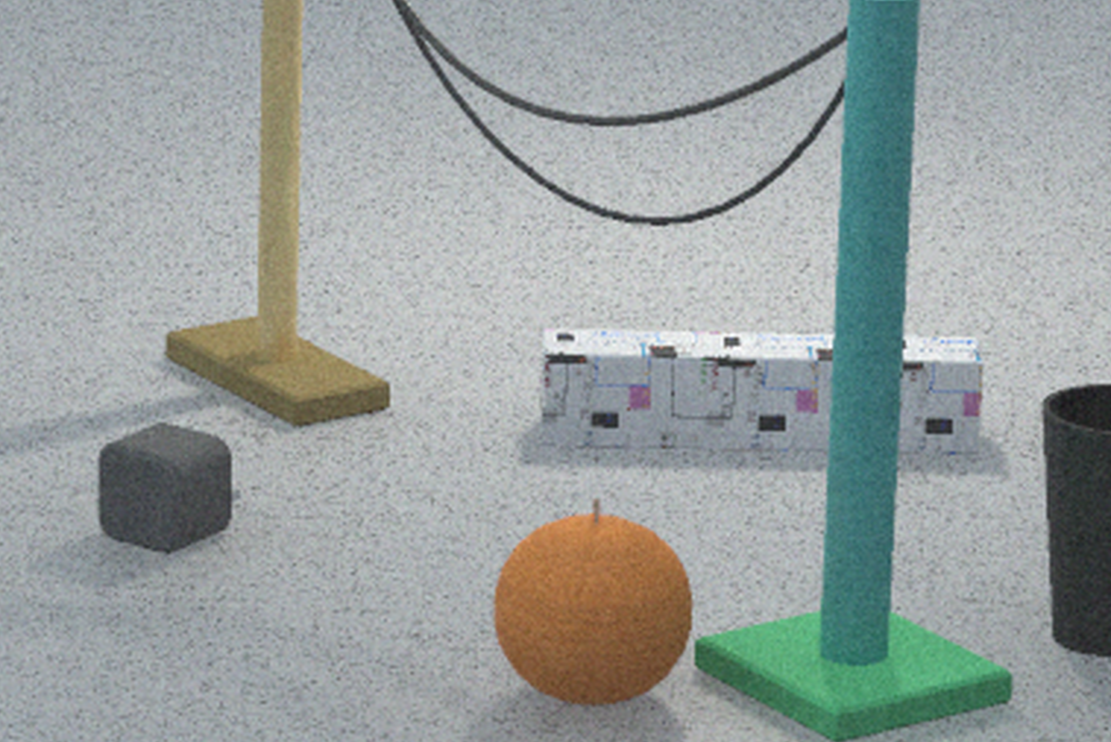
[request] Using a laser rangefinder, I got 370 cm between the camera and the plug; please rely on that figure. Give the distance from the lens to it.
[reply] 370 cm
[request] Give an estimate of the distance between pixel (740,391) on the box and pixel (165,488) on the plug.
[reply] 41 cm
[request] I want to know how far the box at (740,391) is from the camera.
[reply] 392 cm
